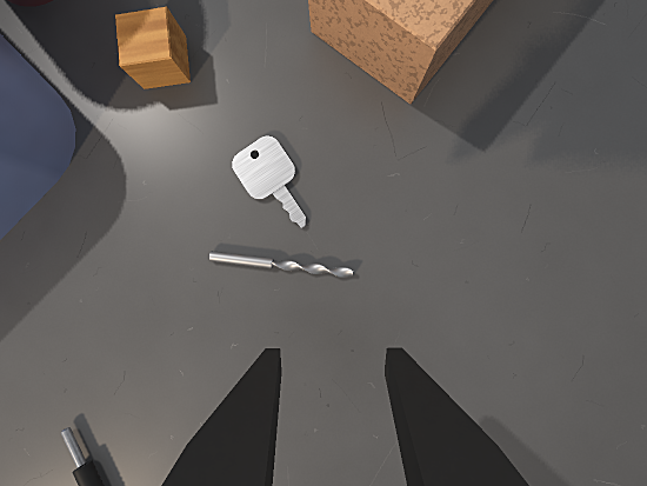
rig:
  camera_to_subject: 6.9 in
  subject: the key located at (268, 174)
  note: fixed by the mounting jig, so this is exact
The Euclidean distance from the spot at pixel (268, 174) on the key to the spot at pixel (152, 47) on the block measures 2.7 in.
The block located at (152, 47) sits 6.3 in from the camera.
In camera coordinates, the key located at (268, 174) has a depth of 6.9 in.
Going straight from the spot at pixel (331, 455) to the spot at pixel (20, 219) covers 7.1 in.
